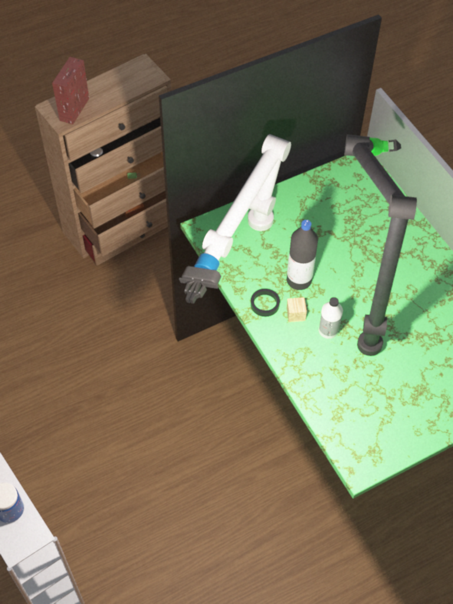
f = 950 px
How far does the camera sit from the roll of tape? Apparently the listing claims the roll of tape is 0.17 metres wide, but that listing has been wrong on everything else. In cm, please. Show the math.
Actual span ~ 9.6 cm
Endpoints: (250, 302), (279, 302)
Span in pixels = 279 - 250 = 29 px
Distance from the camera = focal length * actual span / span in pixels = 950 * 9.6 / 29 = 314.5 cm
